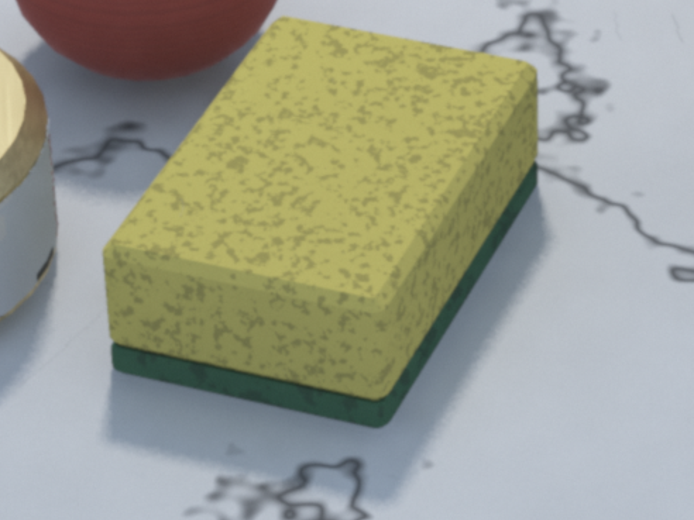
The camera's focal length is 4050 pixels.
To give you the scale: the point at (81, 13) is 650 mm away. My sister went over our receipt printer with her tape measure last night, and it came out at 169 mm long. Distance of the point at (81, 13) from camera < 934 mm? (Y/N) Y
